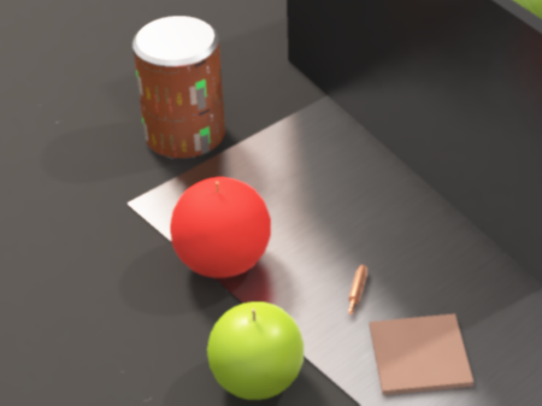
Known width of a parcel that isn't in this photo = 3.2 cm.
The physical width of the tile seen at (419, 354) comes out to 6.6 cm.
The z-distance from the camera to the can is 100.1 cm.
